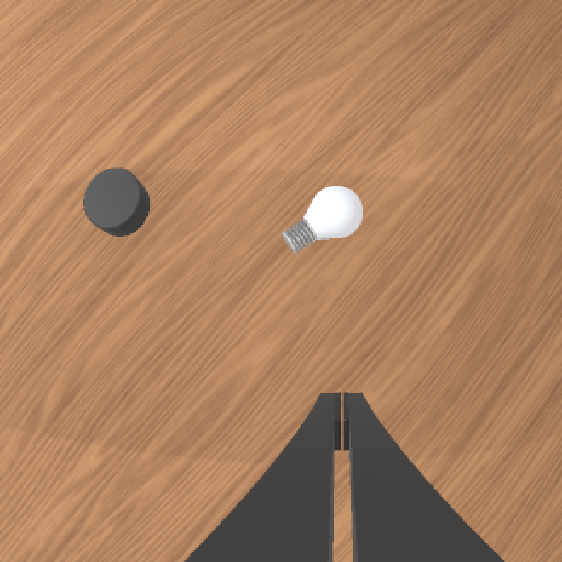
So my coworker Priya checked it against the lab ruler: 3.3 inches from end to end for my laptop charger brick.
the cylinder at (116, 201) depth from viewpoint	11 inches
